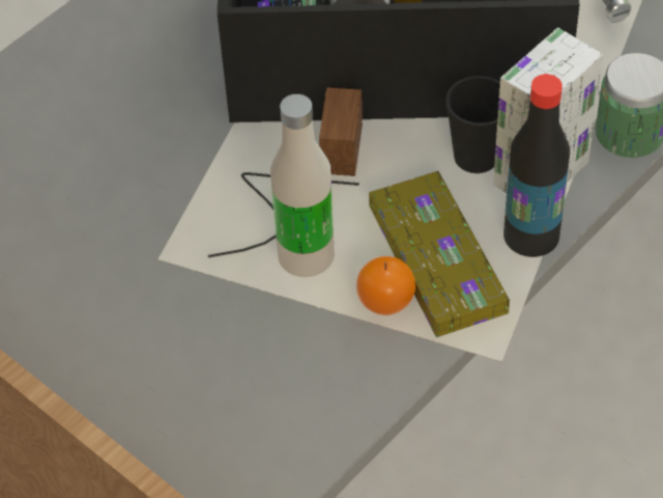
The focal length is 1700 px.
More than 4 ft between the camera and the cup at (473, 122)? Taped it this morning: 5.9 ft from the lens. Yes.
